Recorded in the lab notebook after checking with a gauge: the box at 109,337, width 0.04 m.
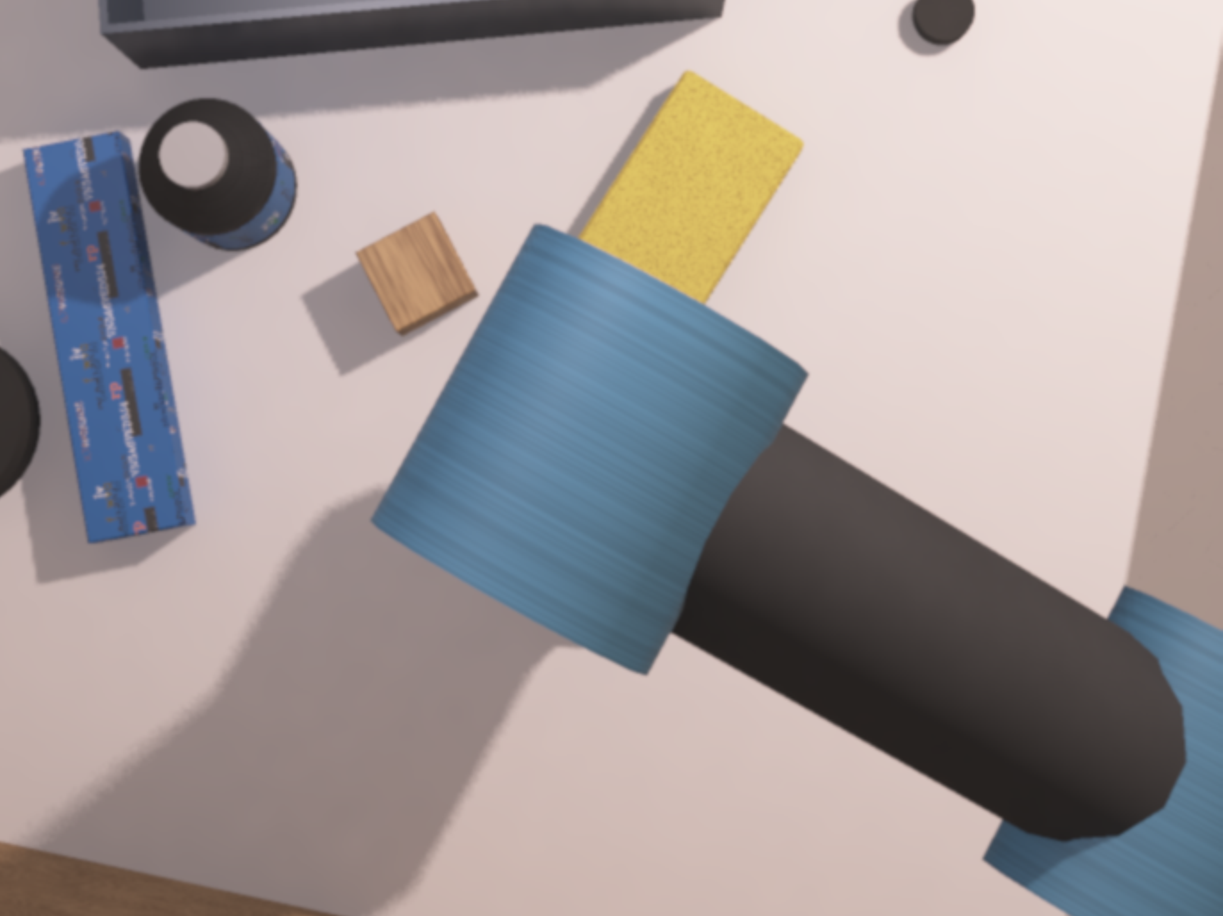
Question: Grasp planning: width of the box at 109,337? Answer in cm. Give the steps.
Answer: Actual span ~ 4.0 cm (given)
So the width is 4.0 cm.
